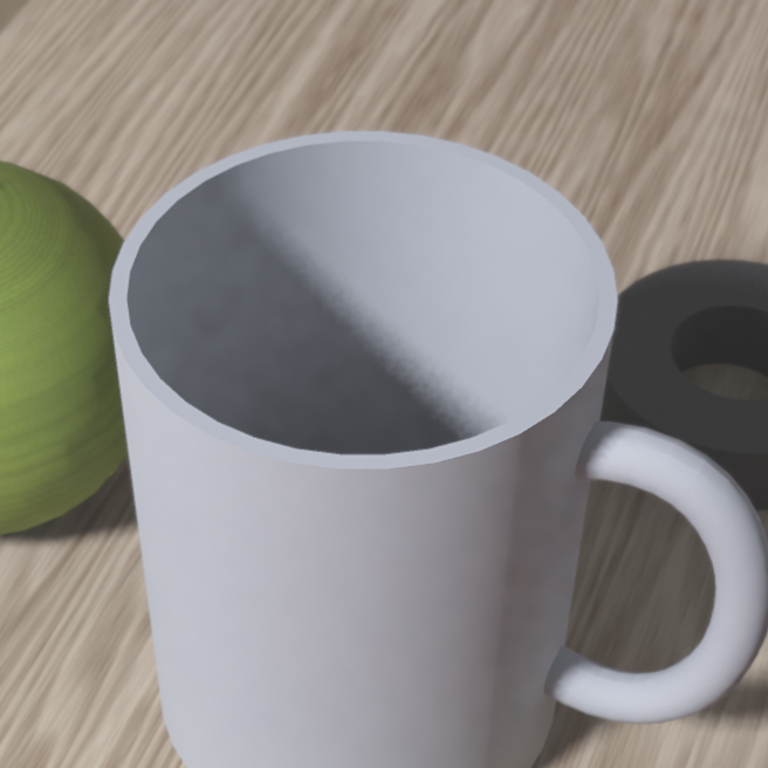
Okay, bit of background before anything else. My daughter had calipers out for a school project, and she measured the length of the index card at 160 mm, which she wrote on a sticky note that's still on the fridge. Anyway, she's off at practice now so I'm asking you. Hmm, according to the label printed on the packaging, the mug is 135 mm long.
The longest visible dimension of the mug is 135 mm.
